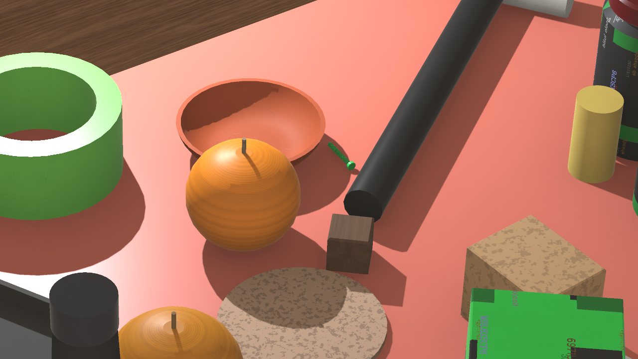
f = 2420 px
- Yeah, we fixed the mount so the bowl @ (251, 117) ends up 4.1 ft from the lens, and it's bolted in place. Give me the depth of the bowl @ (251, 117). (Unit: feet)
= 4.1
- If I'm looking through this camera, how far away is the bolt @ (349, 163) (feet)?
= 4
